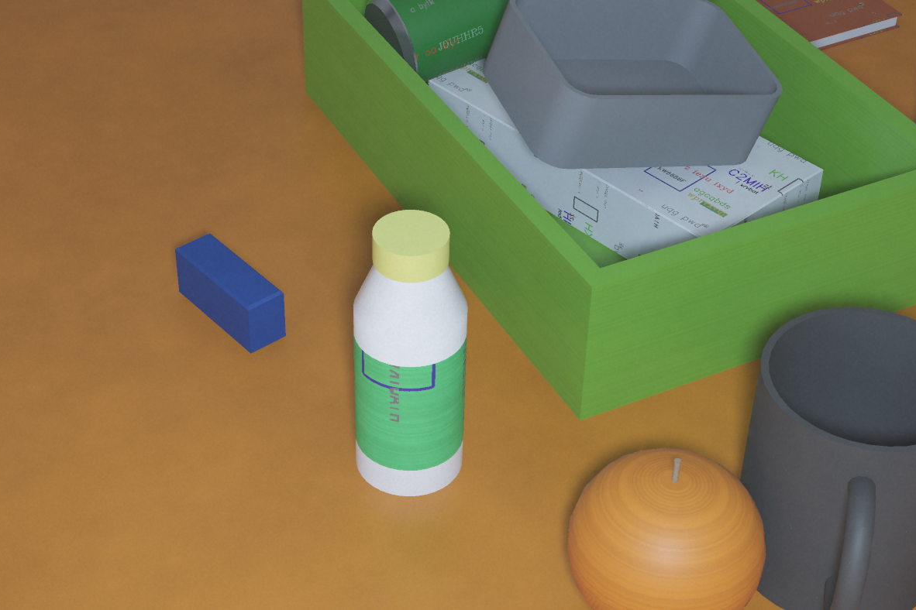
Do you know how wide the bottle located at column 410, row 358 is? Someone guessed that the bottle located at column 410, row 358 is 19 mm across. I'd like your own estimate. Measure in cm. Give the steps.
Depth ≈ 70.5 cm
Opposite edges: (354, 352), (466, 352)
Apparent size = 466 − 354 = 112 px
Focal length ≈ 1770 px
Real size = depth × apparent size / focal length = 70.5 × 112 / 1770 = 4.5 cm
